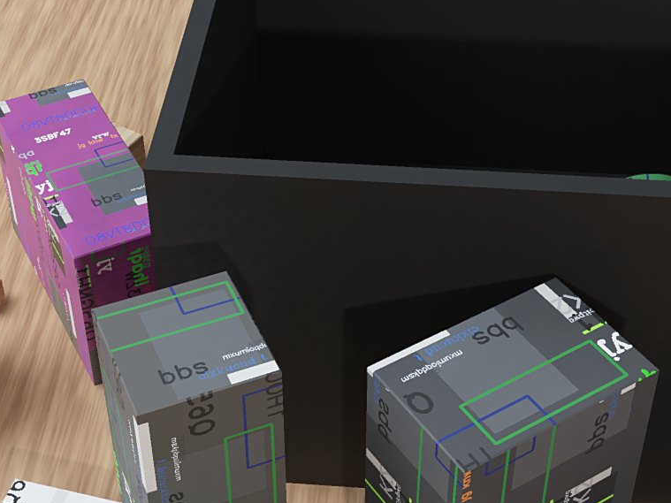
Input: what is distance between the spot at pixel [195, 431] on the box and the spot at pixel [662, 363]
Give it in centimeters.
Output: Looks like 24.9 centimeters.
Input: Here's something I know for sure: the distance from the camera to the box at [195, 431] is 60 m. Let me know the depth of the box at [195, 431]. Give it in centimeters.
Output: Roughly 59.6 centimeters. The 60 m figure must have the wrong number or unit.
